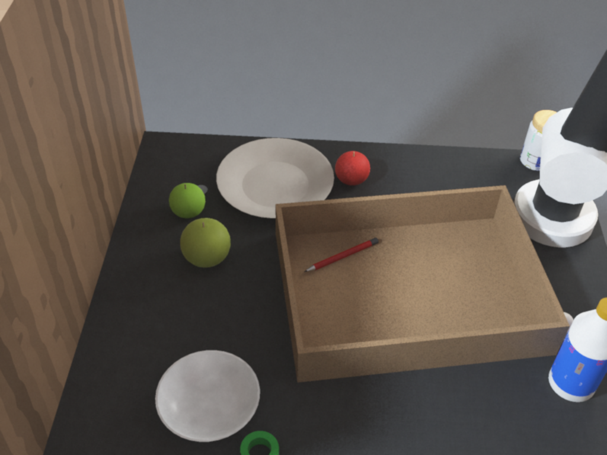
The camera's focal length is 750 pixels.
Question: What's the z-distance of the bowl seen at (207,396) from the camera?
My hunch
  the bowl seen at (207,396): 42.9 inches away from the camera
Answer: 43 inches

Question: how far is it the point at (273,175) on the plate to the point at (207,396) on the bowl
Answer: 18.8 inches

